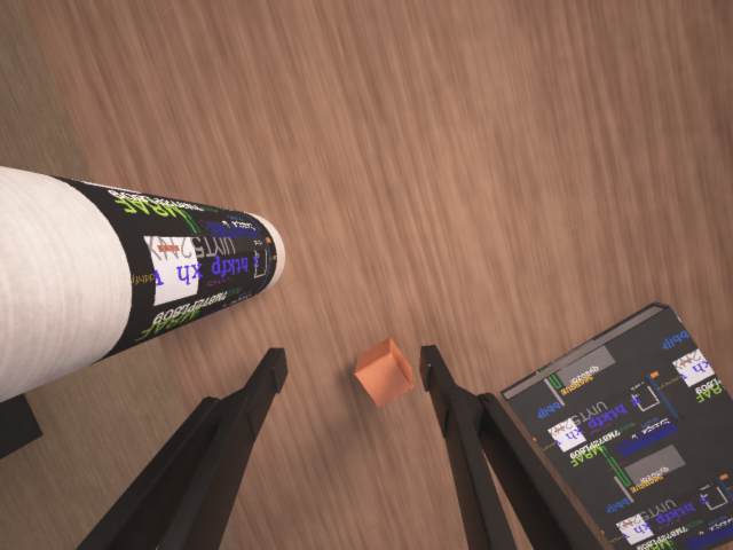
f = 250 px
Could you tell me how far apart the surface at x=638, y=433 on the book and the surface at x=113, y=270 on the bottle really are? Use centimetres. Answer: Approx. 31.7 centimeters
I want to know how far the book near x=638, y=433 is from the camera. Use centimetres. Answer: Approx. 18.5 centimeters
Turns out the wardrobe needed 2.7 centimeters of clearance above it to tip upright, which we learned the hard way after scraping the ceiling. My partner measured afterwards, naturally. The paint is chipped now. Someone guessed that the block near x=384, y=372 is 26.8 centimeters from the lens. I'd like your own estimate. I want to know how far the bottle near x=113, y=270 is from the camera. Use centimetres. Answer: Approx. 7.6 centimeters
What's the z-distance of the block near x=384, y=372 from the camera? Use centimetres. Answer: Approx. 17.5 centimeters
